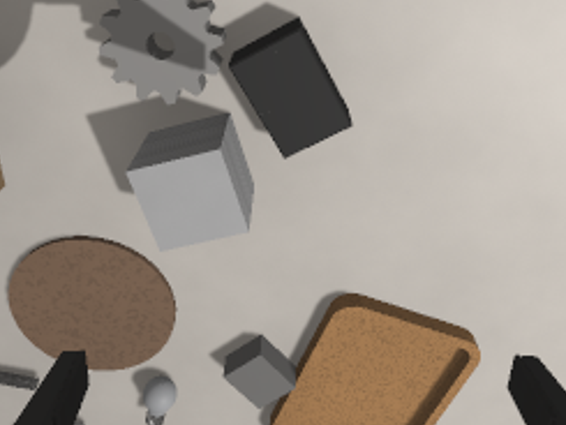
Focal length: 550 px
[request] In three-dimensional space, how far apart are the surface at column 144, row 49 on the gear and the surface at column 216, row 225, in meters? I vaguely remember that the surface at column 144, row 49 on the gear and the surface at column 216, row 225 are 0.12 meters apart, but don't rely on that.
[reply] 0.089 meters
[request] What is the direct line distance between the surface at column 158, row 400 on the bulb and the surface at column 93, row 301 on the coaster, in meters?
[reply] 0.075 meters
